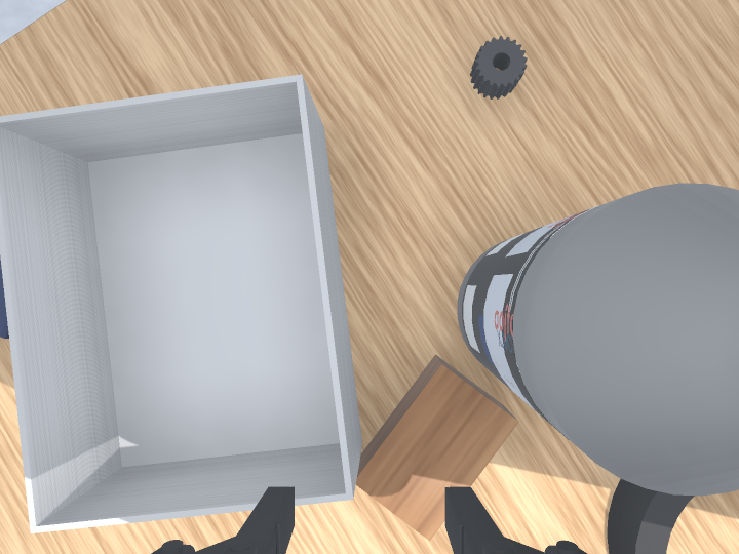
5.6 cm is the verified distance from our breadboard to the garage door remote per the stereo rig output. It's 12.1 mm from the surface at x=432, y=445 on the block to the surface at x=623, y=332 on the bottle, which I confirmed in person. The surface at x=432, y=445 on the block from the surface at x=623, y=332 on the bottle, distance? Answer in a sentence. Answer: About 12.1 cm, going by the photo. Is 12.1 mm a typo?
